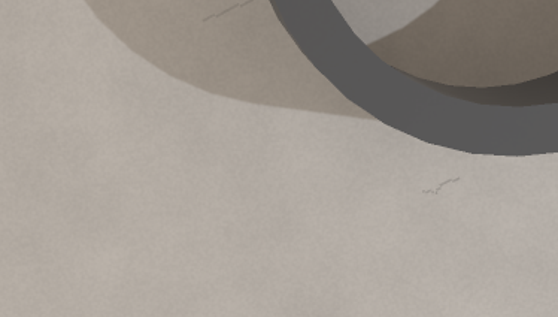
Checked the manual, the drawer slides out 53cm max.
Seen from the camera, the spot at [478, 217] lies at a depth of 22.2cm.
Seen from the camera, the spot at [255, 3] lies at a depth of 21cm.
